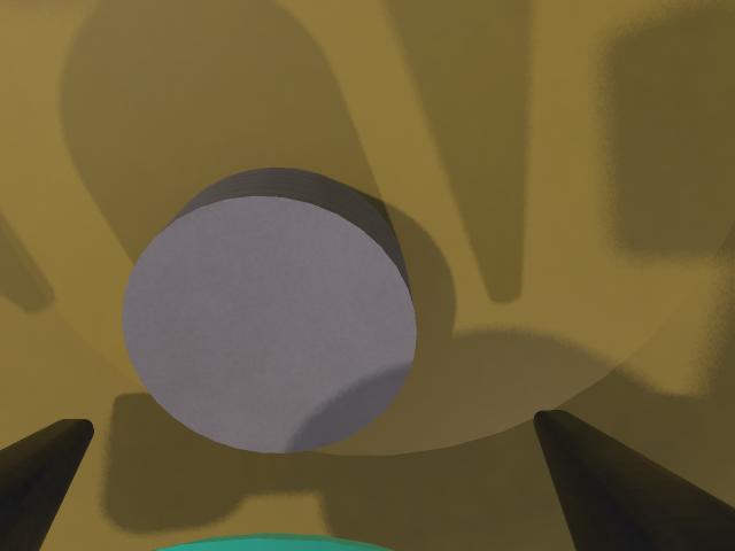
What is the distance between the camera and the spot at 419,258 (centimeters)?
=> 12.3 cm
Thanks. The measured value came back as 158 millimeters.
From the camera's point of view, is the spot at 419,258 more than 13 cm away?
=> yes
